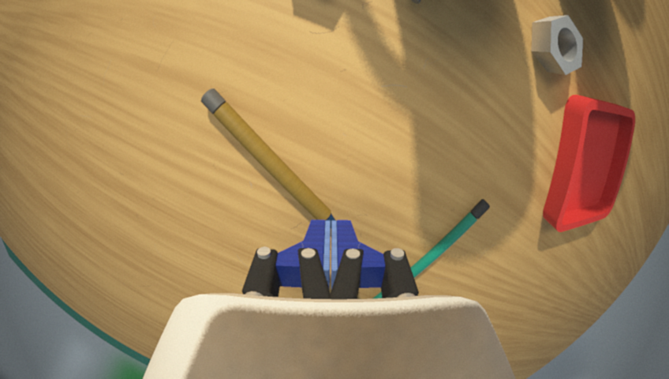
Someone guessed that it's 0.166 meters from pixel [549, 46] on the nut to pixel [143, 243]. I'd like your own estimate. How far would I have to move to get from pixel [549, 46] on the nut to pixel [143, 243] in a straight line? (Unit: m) 0.3 meters
